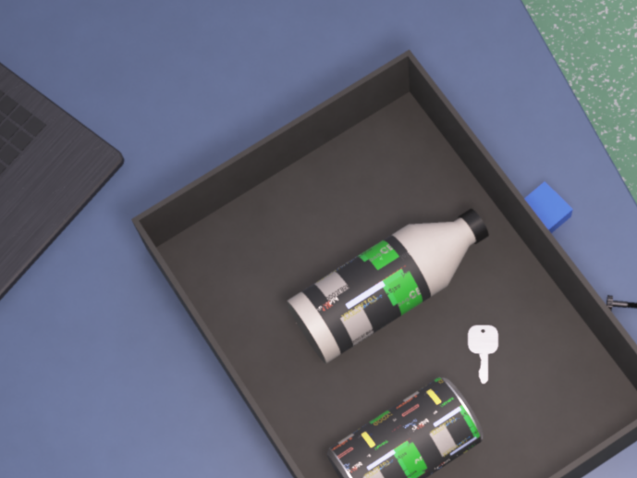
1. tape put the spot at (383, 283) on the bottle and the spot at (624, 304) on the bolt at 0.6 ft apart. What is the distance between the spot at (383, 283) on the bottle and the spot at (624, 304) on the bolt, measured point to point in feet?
0.6 ft
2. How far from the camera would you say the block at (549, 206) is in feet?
3.7 ft
